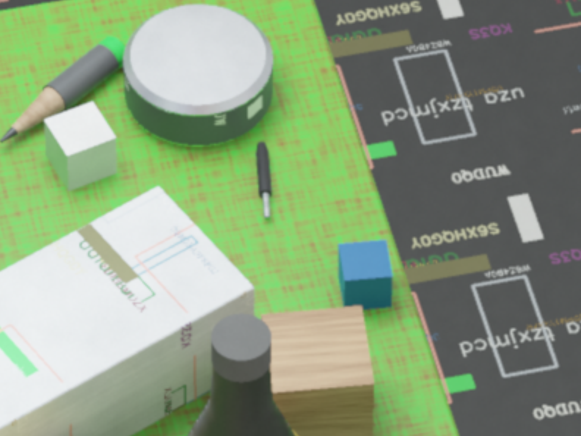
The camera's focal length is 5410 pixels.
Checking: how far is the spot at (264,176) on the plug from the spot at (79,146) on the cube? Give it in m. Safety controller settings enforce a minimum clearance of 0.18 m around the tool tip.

0.11

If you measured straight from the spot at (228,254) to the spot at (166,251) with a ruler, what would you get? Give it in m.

0.09

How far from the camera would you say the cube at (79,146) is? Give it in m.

3.03

